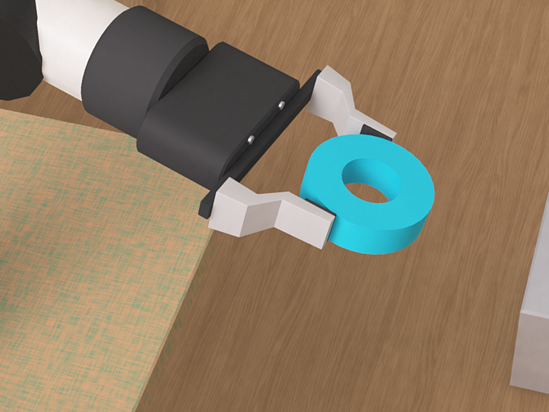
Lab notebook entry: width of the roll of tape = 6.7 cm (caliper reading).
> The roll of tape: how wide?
6.7 cm
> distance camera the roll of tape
That's 64.8 cm.
